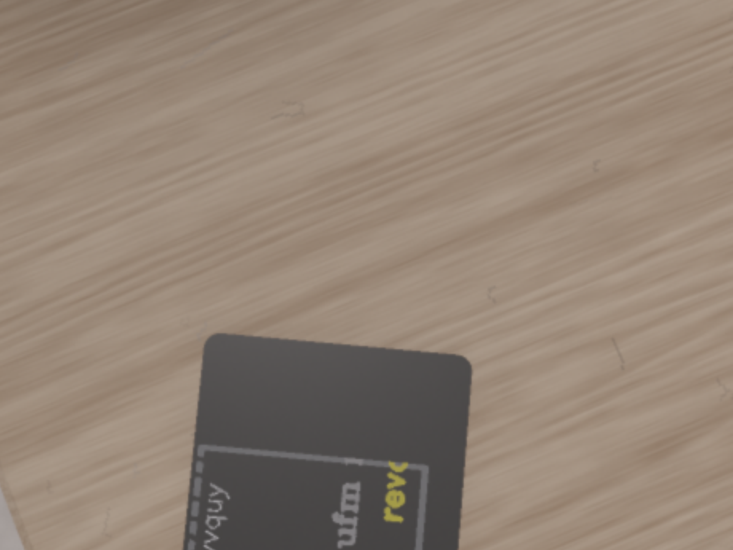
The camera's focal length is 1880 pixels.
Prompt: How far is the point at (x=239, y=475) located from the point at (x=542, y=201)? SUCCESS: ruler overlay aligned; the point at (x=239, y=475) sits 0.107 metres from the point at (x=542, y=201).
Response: 0.107 metres

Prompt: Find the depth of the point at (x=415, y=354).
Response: 0.486 metres

